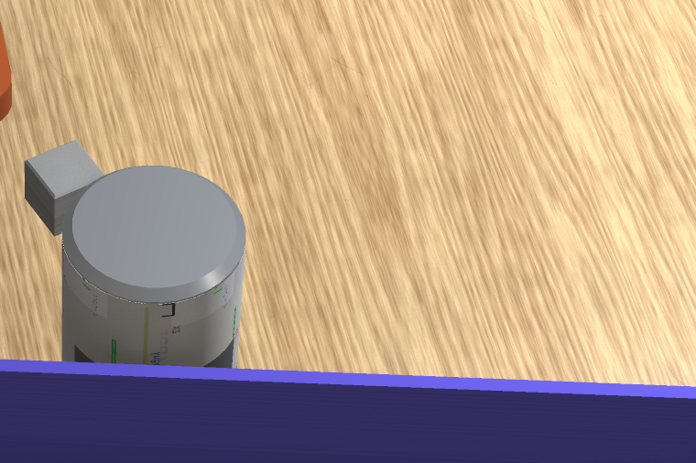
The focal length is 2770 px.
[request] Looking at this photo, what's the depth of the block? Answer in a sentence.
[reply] The z-distance from the camera to the block is 1.238 m.
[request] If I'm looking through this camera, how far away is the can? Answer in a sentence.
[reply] Relative to the camera, the can sits at a depth of 1.092 m.
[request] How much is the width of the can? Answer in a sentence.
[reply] Edge to edge, the can spans 0.073 m.
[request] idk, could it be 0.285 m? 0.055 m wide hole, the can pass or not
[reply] No
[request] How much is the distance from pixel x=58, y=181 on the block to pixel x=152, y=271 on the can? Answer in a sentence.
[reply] The vector from pixel x=58, y=181 on the block to pixel x=152, y=271 on the can has a length of 0.155 m.
